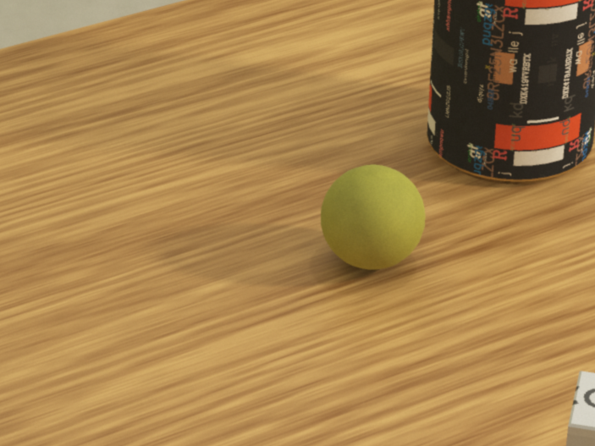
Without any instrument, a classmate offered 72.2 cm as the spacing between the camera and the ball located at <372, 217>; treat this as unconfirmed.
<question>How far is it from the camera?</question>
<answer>87.7 cm.</answer>
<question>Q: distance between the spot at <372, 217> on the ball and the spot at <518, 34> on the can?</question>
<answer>10.5 cm.</answer>
